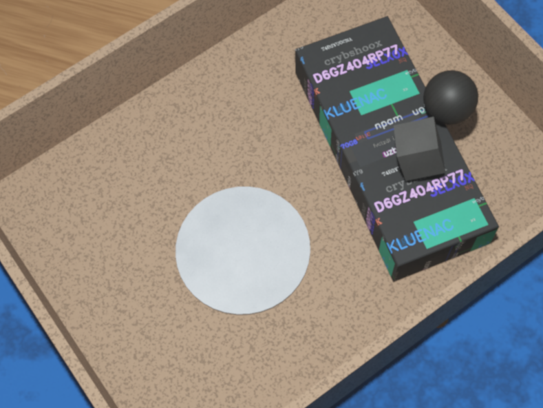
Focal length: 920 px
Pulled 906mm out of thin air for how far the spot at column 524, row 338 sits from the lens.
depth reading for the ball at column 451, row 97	652mm
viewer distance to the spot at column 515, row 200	699mm
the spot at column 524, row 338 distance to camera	662mm
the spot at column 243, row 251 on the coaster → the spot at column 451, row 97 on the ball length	189mm
